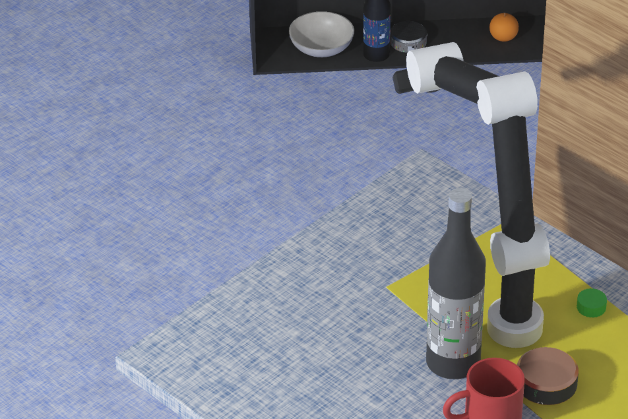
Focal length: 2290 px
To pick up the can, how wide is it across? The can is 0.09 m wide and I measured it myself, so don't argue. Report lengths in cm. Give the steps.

Real size = 9.0 cm (from the question)
There's nothing to calculate: the width is 9.0 cm.
